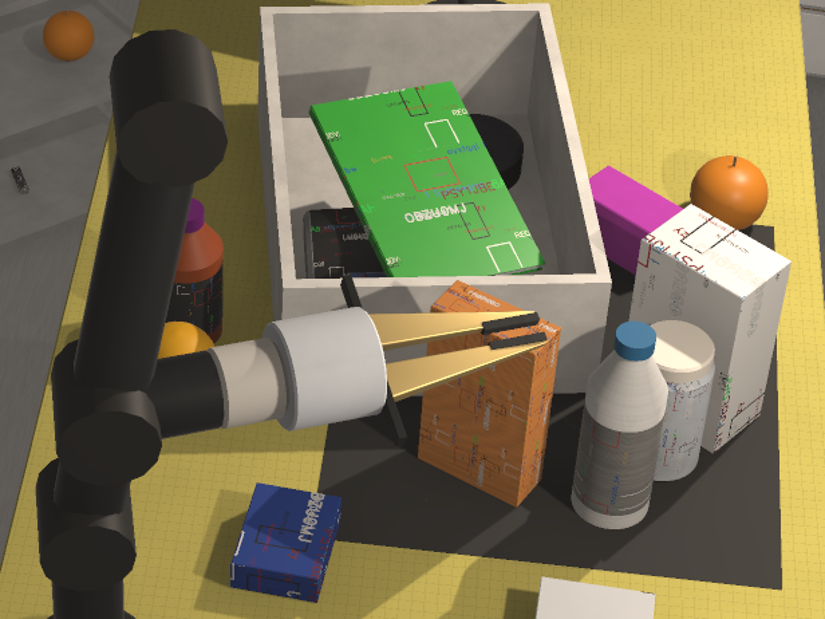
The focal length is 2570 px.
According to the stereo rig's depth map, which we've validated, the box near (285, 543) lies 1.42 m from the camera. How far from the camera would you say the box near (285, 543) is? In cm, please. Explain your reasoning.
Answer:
Distance from the camera ≈ 142.0 cm (your figure)
So the depth is 142.0 cm.
